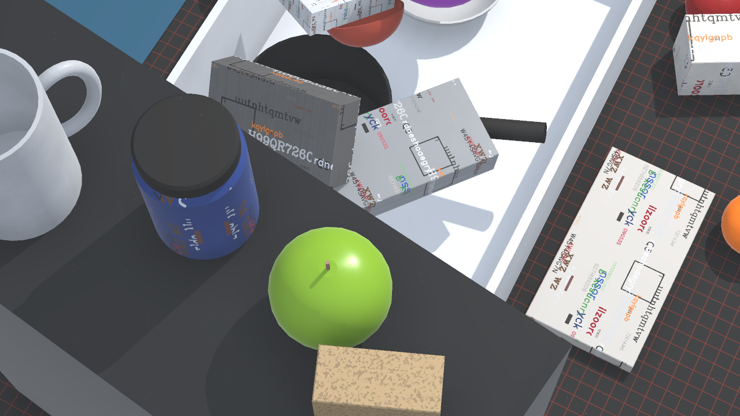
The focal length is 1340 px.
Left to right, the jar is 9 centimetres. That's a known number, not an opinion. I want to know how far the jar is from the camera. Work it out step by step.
Physical size ≈ 9.0 cm (as stated)
Opposite edges: (141, 194), (249, 158)
Size in the image = √((249 - 141)² + (194 - 158)²) = 114 px
Distance from the camera = focal length · physical size / size in the image = 1340 · 9.0 / 114 = 105.8 cm
